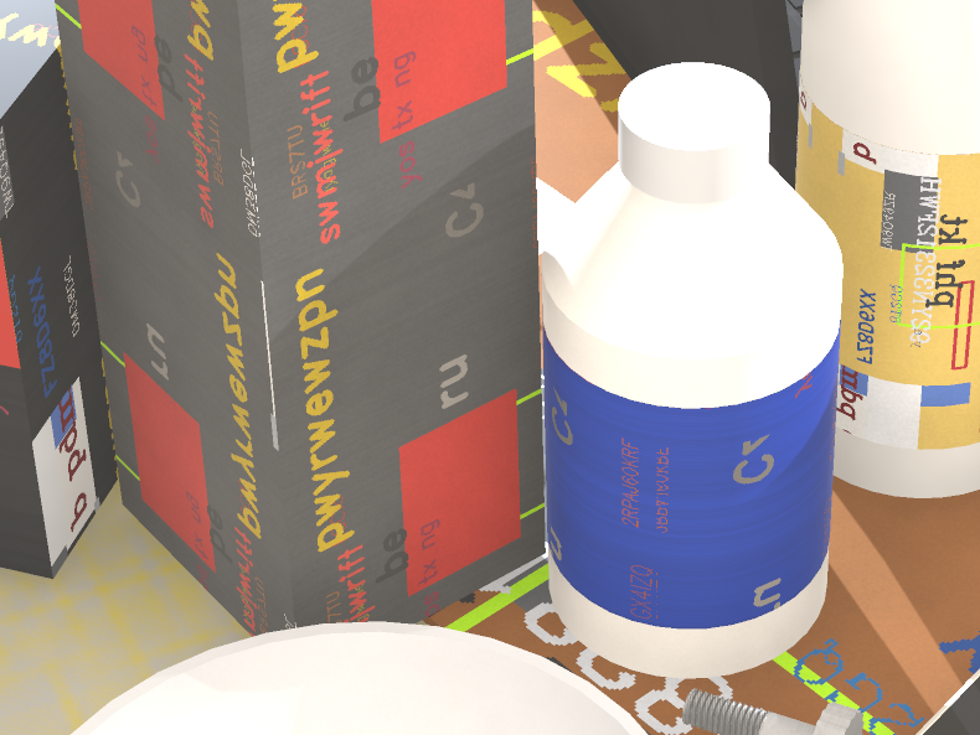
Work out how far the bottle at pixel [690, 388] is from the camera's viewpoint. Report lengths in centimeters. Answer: 64.2
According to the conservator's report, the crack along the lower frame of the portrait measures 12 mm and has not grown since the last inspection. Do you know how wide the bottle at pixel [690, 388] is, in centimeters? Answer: 6.1
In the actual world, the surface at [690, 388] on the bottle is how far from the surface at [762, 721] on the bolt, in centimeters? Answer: 7.5
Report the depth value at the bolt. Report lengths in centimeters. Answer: 66.5
